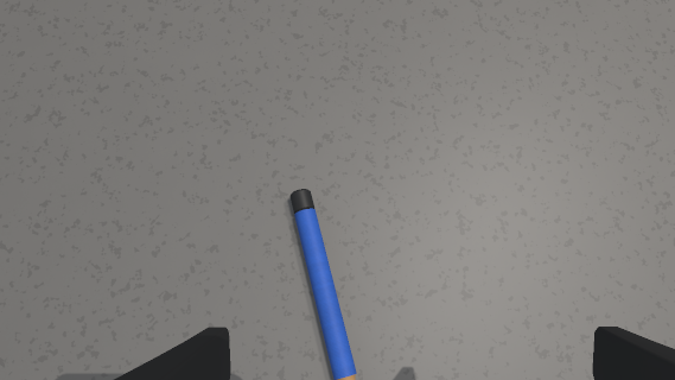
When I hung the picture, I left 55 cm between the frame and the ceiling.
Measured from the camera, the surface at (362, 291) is 22.8 cm away.
